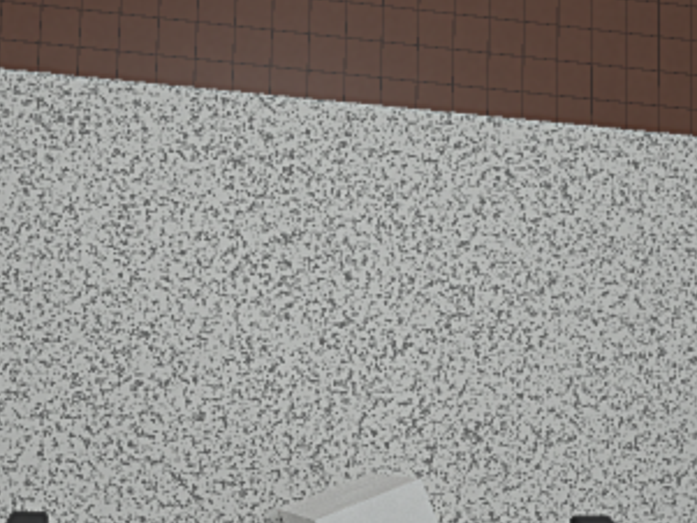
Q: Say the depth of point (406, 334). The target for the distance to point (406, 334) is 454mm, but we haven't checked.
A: around 423mm
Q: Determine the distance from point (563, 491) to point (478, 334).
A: around 82mm
